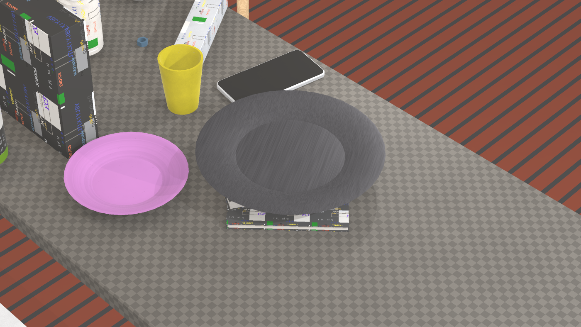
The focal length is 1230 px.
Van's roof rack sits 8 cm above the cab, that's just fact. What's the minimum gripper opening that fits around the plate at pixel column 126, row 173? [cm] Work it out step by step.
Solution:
Depth ~ 172.5 cm
Endpoints: (64, 173), (188, 173)
Size in pixels = 188 - 64 = 124 px
Real size = depth * size in pixels / focal length = 172.5 * 124 / 1230 = 17.4 cm
